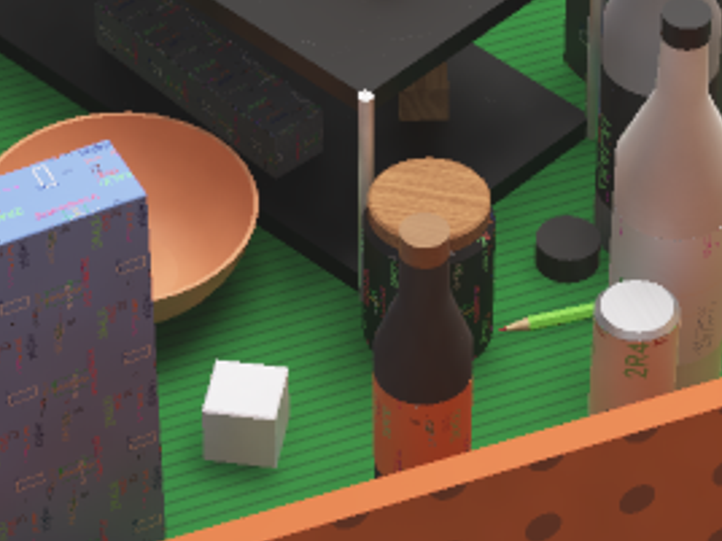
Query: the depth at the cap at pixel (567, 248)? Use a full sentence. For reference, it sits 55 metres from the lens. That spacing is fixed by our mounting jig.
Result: I think there's been a mix-up: it looks like 2.61 metres, not 55 metres.
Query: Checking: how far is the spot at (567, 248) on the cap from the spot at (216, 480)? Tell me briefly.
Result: I'd say 0.29 metres.
